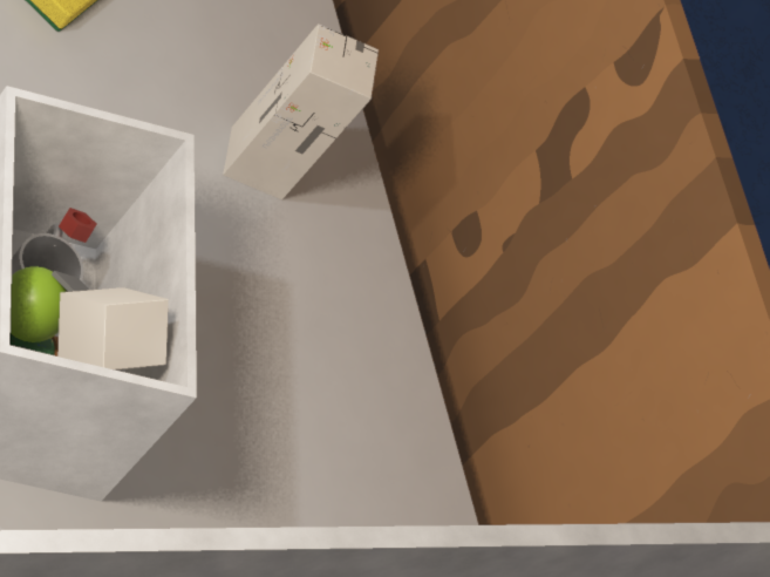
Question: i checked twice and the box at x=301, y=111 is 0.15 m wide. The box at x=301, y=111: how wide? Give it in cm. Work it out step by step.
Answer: Actual size ≈ 15.0 cm (your figure)
There's nothing to calculate: the width is 15.0 cm.
